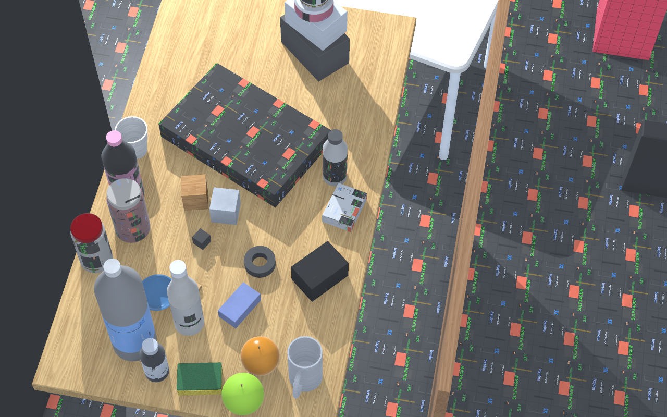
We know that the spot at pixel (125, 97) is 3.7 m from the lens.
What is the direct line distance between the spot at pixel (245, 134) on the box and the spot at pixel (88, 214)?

Around 0.37 m

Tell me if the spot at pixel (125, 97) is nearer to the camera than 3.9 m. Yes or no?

Yes

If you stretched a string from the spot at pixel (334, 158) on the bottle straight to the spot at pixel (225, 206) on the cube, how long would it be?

Around 0.23 m

